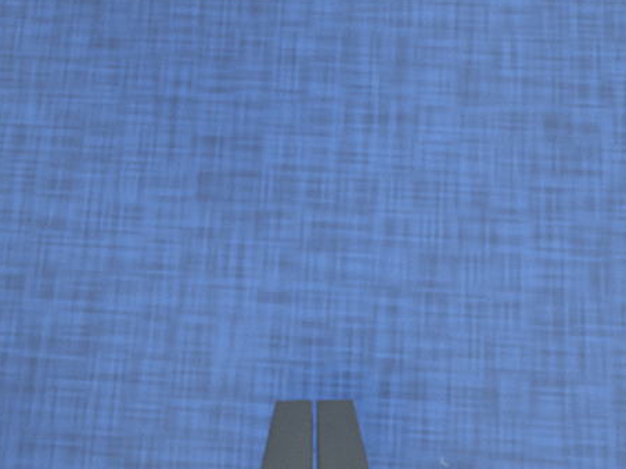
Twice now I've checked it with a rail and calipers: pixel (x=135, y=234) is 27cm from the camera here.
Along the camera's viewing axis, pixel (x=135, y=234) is 27cm out.
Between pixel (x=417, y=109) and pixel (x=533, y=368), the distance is 13cm.
